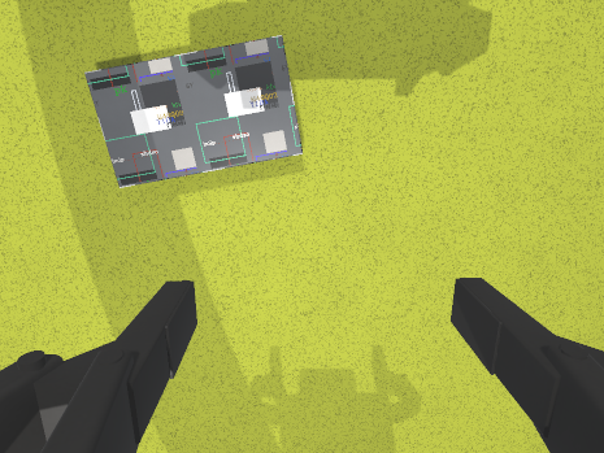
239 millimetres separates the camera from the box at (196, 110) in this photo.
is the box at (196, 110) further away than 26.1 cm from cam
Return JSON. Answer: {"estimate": false}
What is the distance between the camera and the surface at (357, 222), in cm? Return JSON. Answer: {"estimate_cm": 28.6}
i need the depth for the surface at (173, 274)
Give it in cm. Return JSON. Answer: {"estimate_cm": 29.1}
